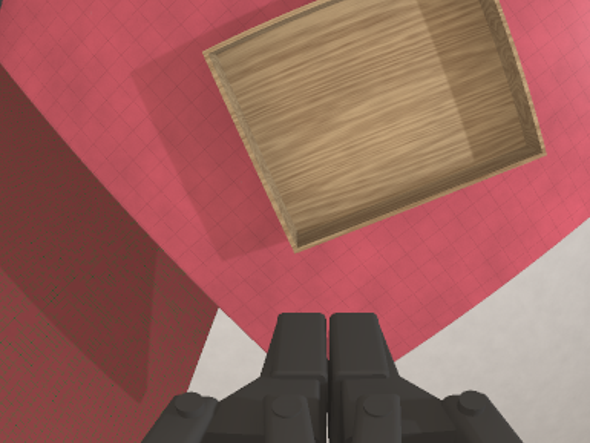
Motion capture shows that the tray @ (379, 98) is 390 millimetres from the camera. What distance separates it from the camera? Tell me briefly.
The depth is 390 millimetres.

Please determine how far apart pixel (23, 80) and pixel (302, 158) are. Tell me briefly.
292 millimetres

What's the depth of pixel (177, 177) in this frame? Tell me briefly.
It's 425 millimetres away.

